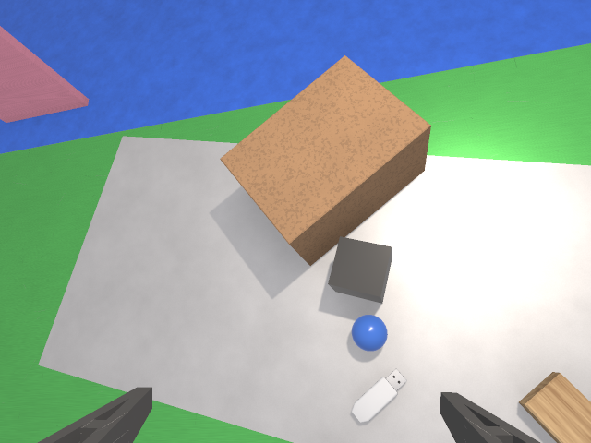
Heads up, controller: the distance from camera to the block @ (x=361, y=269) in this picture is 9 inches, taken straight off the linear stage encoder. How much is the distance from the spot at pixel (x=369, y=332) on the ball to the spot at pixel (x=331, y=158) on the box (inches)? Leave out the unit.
4.2
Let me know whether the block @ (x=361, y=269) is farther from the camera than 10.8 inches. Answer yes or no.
no
